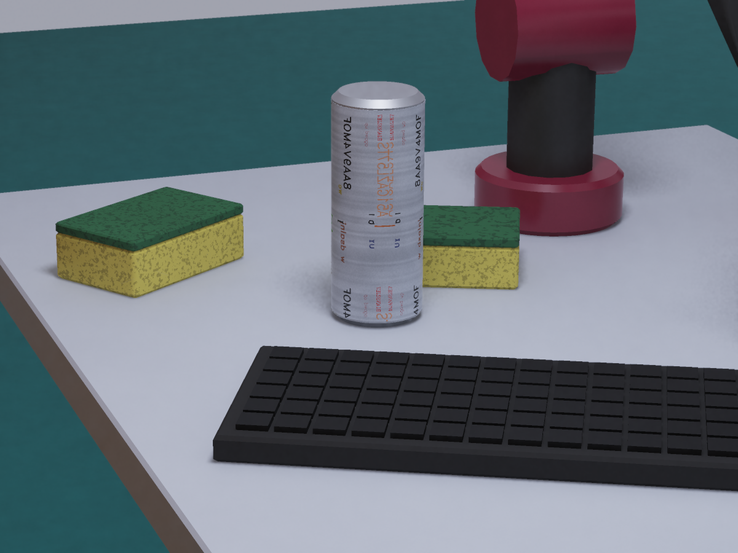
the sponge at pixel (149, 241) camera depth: 1.27 m
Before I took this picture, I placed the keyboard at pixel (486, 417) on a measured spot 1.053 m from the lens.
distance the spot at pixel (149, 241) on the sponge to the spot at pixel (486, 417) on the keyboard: 0.301 m
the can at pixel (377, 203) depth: 1.198 m
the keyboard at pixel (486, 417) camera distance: 1.053 m
